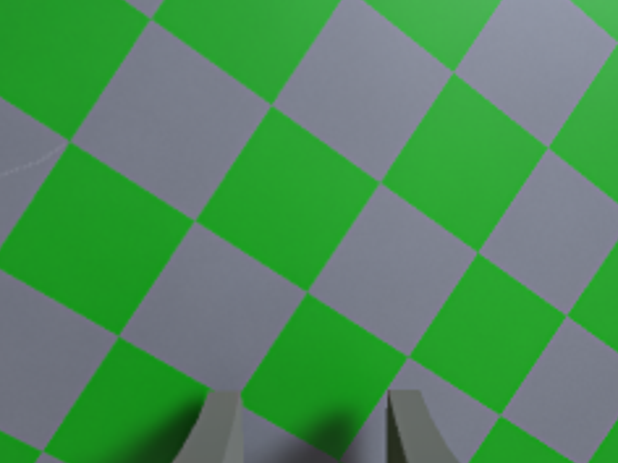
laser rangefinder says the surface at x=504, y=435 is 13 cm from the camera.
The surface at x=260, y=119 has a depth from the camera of 11 cm.
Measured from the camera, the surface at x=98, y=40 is 11 cm away.
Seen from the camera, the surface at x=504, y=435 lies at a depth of 13 cm.
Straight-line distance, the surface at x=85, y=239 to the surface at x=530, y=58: 8 cm.
